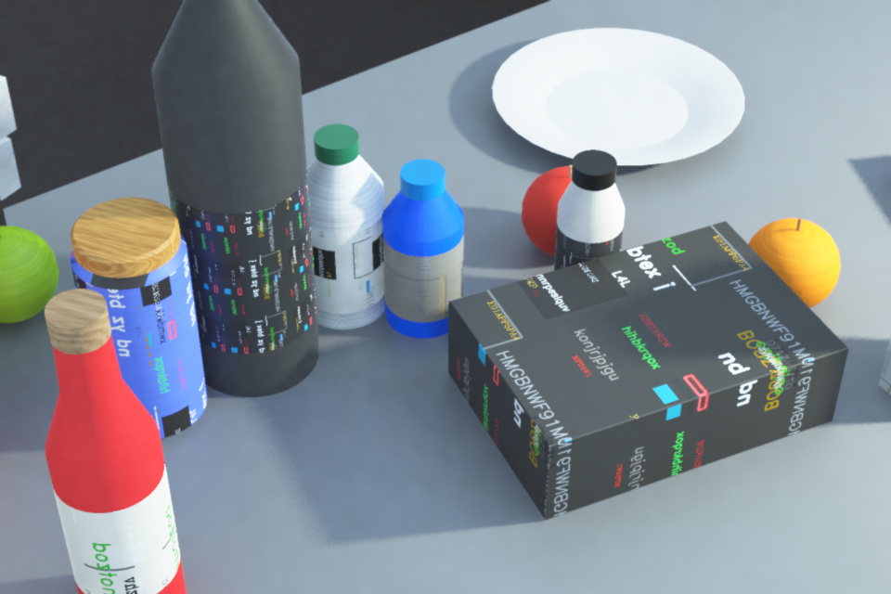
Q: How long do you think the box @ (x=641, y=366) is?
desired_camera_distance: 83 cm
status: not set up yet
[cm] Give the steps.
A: Depth: about 101.5 cm
Edges: (477, 417), (805, 304)
Span in the image = sqrt((805 - 477)^2 + (417 - 304)^2) = 347 px
Focal length: about 1550 px
True span = depth * span in the image / focal length = 101.5 * 347 / 1550 = 22.7 cm
